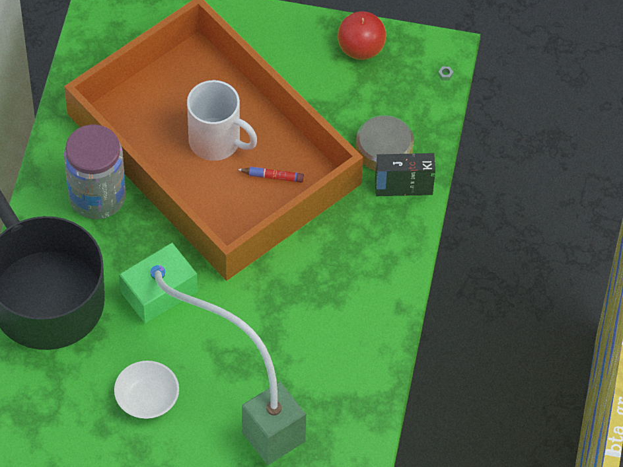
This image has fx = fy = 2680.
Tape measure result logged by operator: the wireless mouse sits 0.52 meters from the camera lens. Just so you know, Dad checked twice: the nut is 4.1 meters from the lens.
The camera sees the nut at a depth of 4.1 meters.
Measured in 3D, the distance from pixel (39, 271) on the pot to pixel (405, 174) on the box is 0.56 meters.
